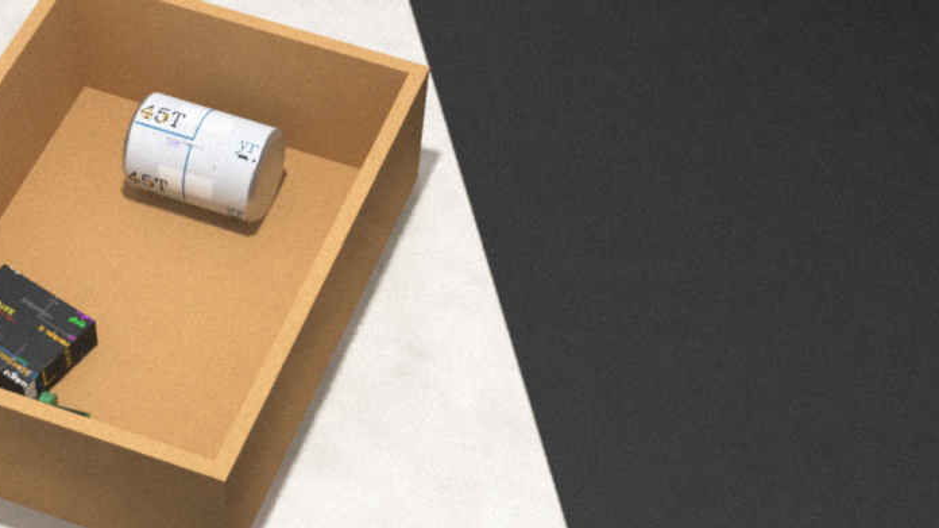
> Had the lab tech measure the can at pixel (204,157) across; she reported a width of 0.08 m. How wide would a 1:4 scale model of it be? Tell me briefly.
It works out to 0.02 m.
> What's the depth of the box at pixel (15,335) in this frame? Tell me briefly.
The camera is 1.45 m from the box at pixel (15,335).
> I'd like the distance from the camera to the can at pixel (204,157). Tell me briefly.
Depth: 1.5 m.
